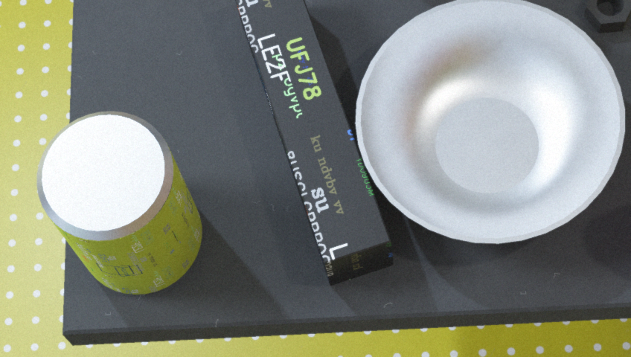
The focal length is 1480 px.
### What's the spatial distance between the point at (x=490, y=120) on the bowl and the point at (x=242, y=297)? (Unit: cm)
I'd say 18.4 centimeters.

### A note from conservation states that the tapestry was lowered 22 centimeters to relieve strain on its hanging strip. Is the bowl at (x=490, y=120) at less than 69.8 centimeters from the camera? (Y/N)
N

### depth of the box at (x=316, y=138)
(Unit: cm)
About 85.2 centimeters from the camera.

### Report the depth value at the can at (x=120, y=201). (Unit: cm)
77.8 centimeters.

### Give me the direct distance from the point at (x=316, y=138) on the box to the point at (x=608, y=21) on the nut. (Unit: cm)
Straight line: 19.7 centimeters.

